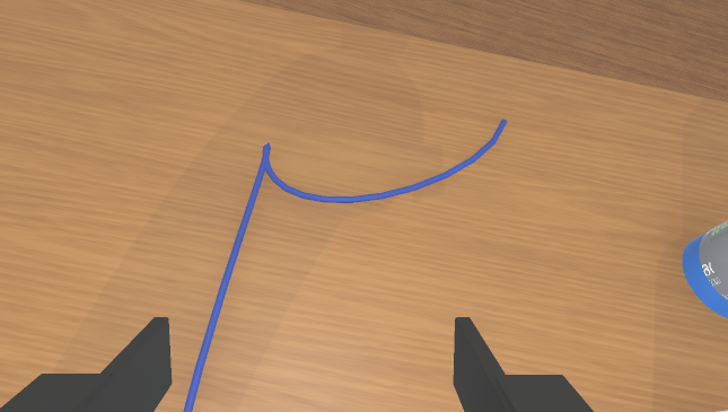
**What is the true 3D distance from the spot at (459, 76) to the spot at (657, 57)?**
approximately 1690 millimetres

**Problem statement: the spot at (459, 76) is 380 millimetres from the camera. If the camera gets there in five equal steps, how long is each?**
76 millimetres

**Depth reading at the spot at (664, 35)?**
approximately 1776 millimetres

